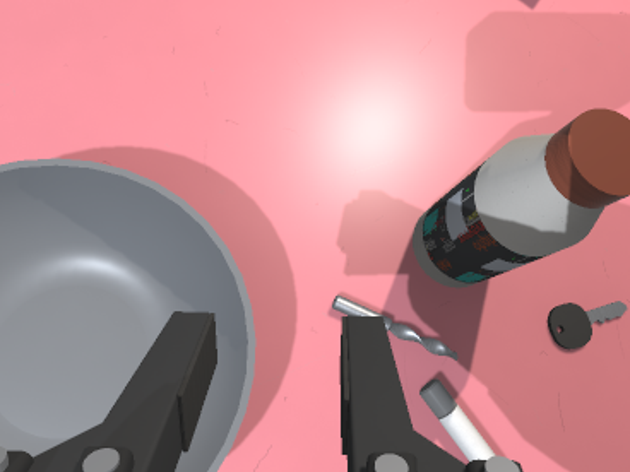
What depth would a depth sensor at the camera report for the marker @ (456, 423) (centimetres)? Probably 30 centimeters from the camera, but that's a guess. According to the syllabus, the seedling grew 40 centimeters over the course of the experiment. 24 centimeters.
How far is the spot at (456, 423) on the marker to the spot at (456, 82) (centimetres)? 19 centimeters.
